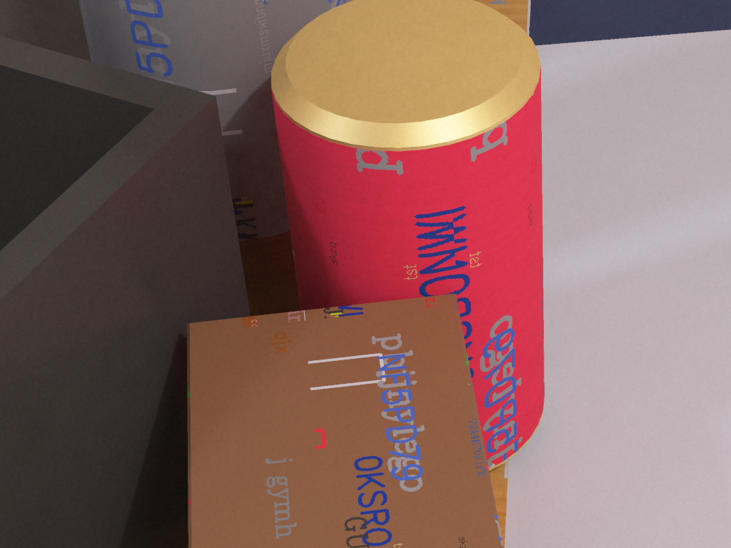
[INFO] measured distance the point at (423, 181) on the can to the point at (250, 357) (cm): 6
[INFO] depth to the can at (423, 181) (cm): 41
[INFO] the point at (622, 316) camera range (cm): 53
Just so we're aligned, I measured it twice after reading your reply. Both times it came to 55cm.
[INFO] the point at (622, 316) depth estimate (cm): 55
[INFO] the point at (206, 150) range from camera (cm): 44
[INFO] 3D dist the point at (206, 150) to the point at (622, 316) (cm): 17
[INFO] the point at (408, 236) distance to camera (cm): 43
